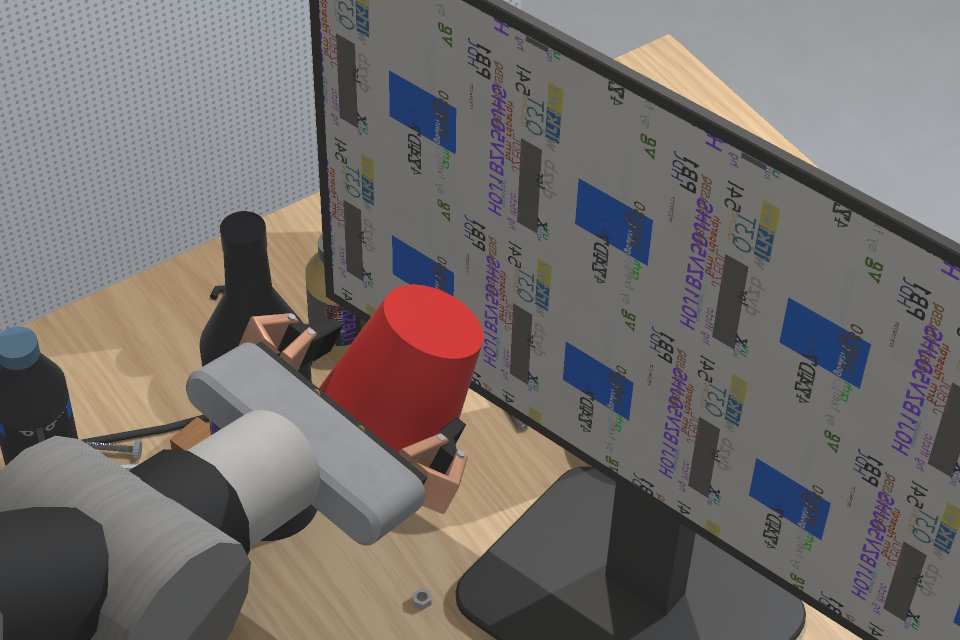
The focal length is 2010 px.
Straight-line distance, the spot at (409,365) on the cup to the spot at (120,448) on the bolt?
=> The distance is about 47.4 cm.
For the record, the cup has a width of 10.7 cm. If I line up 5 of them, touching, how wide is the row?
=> It works out to 53.5 cm.
